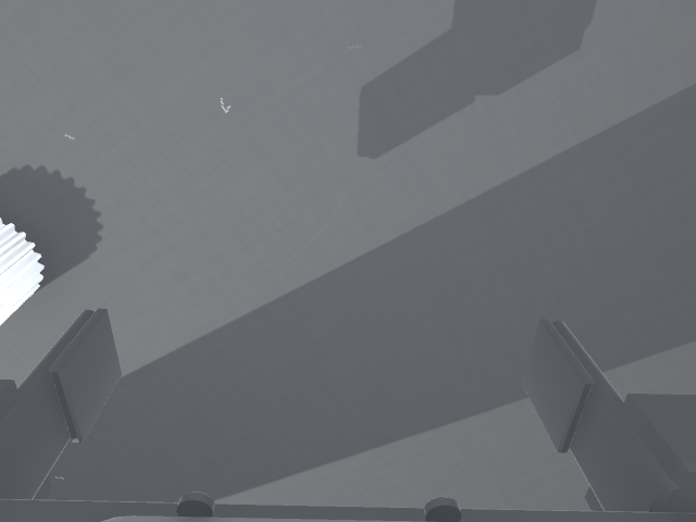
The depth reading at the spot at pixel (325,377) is 19cm.
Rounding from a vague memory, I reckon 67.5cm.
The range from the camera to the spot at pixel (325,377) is 19cm.
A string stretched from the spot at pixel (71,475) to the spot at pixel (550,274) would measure 22.3cm.
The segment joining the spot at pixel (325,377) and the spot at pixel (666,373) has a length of 13.7cm.
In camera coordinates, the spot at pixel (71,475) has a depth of 21.1cm.
